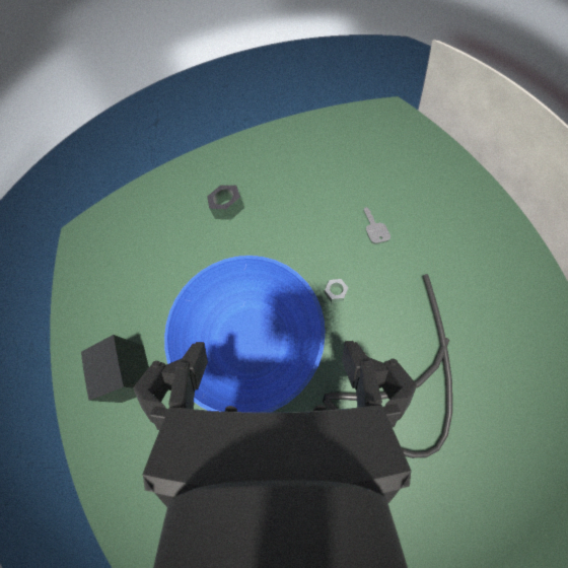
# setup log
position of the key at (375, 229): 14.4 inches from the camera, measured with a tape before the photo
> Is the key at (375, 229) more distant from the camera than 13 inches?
yes
